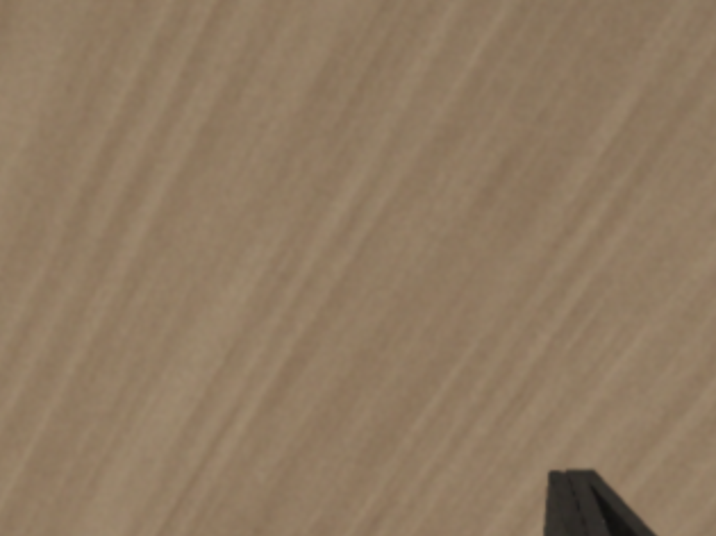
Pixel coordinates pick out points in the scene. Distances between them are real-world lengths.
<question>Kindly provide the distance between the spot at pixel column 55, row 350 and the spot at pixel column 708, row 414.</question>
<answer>14.1 cm.</answer>
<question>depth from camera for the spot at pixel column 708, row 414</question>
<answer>23.9 cm.</answer>
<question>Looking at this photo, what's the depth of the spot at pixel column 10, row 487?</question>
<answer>24.8 cm.</answer>
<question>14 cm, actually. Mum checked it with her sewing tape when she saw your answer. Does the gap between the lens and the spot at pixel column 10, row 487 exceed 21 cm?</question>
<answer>Nope.</answer>
